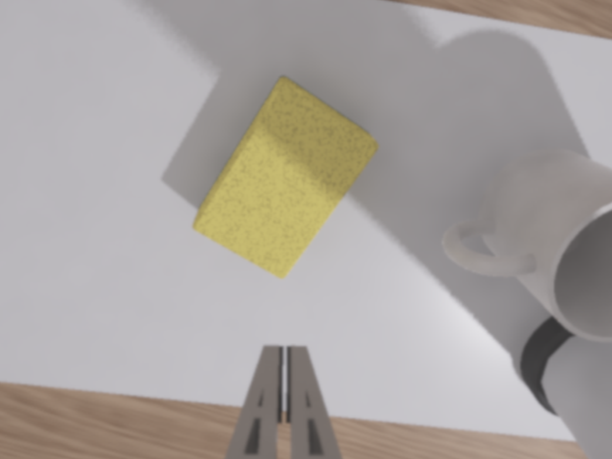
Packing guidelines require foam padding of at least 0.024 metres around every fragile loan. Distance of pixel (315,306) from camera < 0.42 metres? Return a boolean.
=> True
